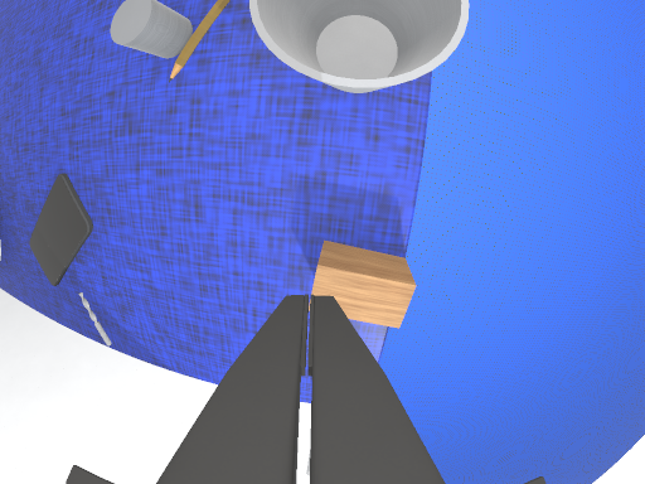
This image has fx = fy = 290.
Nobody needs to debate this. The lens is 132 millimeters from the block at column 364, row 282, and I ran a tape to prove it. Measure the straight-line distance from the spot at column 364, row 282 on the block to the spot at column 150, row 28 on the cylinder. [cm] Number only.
16.3
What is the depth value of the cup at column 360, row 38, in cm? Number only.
11.8
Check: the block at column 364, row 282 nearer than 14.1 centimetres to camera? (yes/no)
Yes
